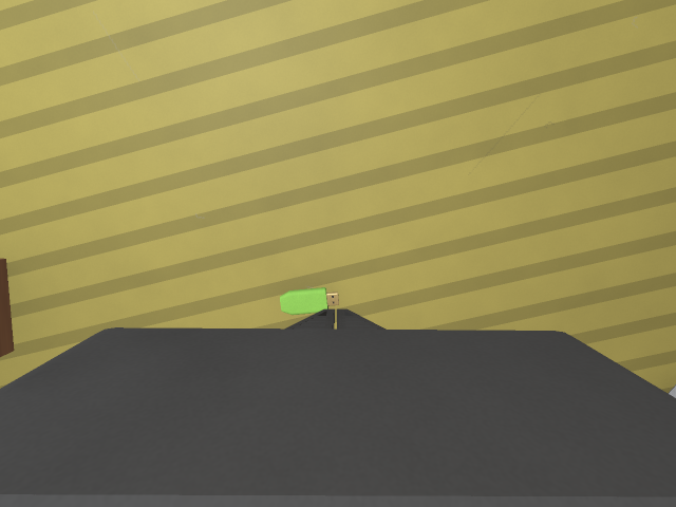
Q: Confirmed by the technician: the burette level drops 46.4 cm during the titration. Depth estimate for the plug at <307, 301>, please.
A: ~18.2 cm.
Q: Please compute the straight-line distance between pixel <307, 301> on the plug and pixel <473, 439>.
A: ~14.5 cm.
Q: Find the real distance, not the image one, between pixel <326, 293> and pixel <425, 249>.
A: ~6.4 cm.
